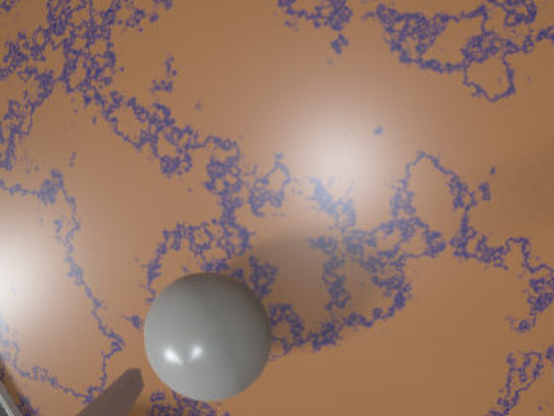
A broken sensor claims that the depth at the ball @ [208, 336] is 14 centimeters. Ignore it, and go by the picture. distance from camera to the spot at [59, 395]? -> 19.5 centimeters.
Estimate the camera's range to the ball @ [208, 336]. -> 13.1 centimeters.
